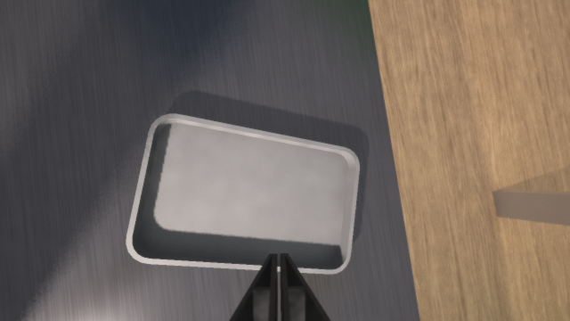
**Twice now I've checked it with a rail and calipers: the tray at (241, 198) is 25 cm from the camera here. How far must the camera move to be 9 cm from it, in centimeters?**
16 cm

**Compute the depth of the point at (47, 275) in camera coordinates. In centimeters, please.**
approximately 21 cm

